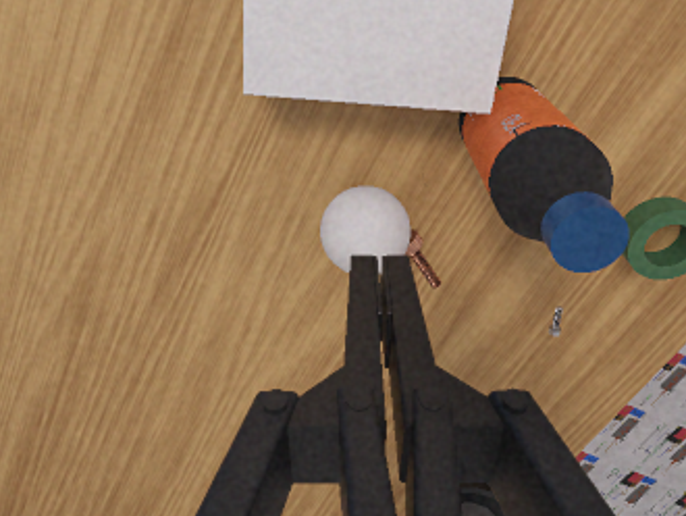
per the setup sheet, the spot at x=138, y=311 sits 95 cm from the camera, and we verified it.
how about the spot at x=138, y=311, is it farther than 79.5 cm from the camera yes
